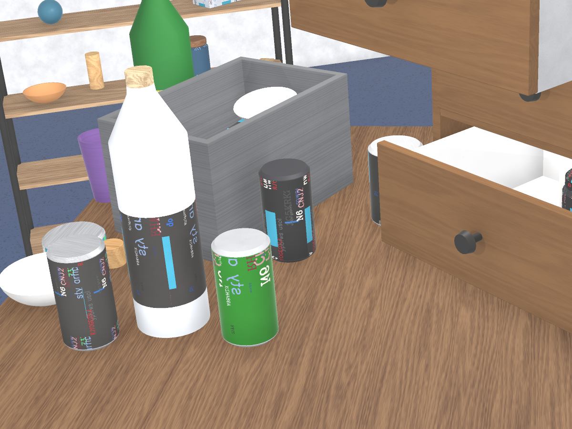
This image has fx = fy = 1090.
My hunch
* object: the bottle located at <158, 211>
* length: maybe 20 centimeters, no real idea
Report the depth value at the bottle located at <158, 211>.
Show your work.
Physical size: about 31.7 cm
Opposite edges: (136, 66), (178, 336)
Size in pixels = sqrt((178 - 136)^2 + (336 - 66)^2) = 273 px
Distance from the camera = focal length * physical size / size in pixels = 1090 * 31.7 / 273 = 126.6 cm
